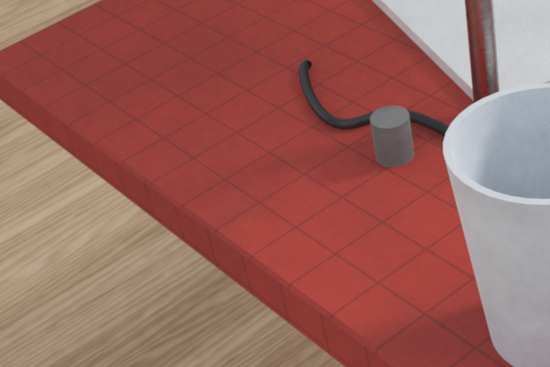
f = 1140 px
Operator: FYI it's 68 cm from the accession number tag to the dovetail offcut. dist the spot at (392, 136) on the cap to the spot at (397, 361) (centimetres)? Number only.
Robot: 13
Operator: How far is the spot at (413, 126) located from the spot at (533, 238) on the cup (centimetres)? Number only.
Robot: 21
